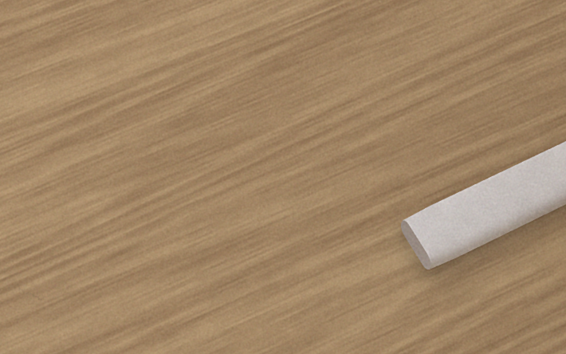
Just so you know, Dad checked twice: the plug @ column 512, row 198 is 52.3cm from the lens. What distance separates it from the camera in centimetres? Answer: 52.3 centimetres
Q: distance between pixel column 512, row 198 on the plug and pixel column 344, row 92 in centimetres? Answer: 5.4 centimetres
